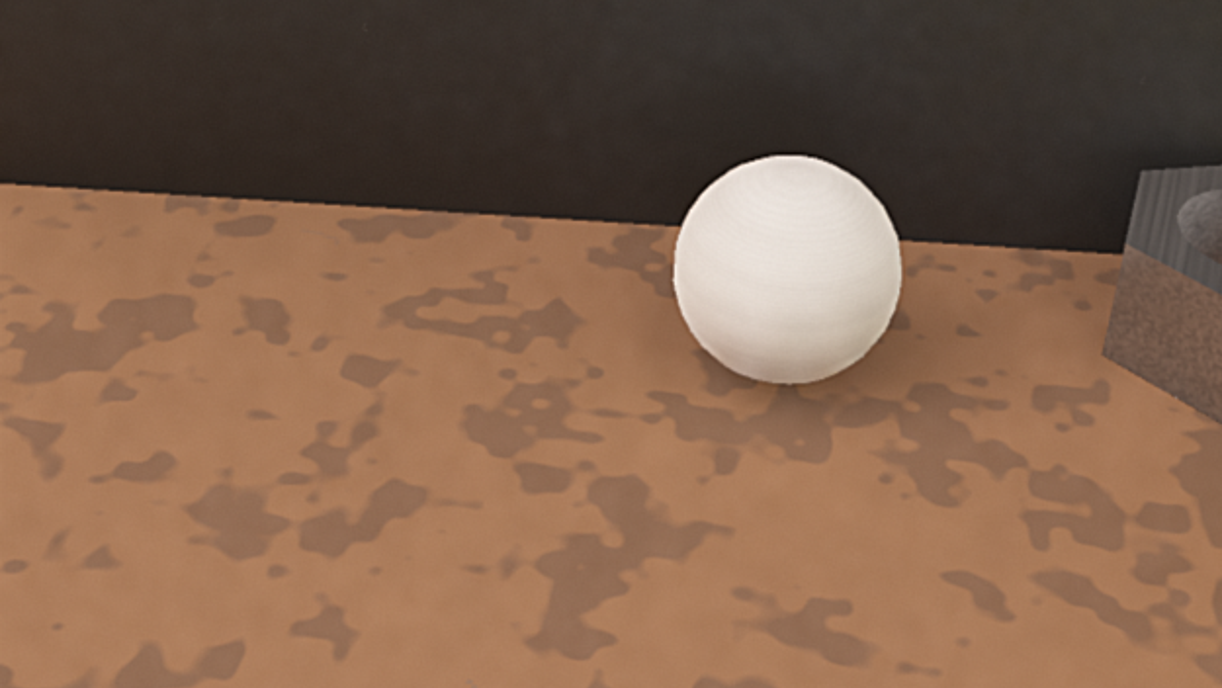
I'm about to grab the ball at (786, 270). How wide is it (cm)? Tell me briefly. Just about 2.6 centimeters.
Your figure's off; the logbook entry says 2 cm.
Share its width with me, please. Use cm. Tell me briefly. 2 centimeters wide.
